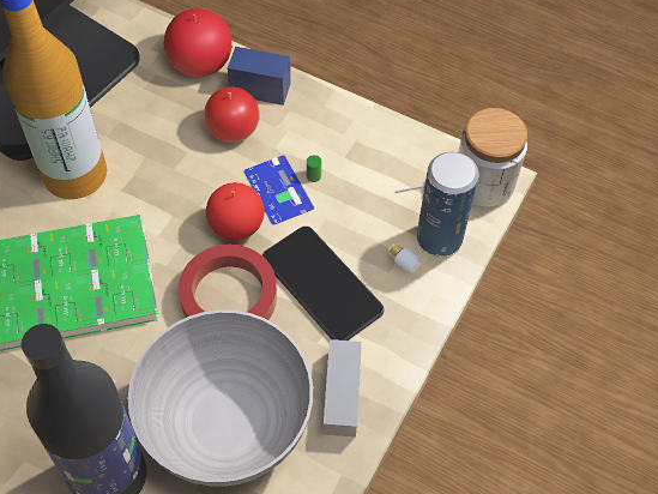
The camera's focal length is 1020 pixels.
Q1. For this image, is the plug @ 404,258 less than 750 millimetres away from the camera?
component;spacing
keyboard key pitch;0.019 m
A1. no

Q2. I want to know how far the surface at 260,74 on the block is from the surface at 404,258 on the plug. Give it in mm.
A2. about 291 millimetres

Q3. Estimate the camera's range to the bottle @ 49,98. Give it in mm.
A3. about 1039 millimetres

